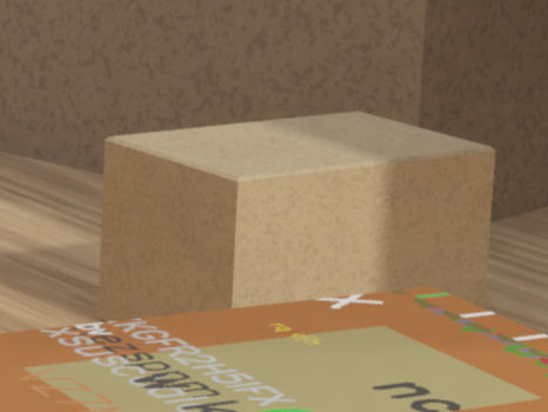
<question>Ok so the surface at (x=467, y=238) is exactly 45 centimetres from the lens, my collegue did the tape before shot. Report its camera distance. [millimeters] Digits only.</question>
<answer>450</answer>
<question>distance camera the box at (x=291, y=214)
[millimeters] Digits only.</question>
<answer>422</answer>
